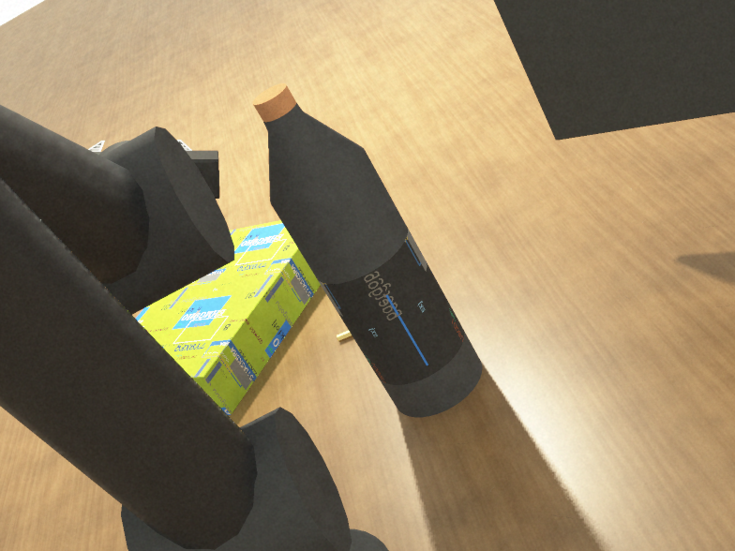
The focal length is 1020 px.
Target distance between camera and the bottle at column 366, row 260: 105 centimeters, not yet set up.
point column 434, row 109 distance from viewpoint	147.2 centimeters
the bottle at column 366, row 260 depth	81.9 centimeters
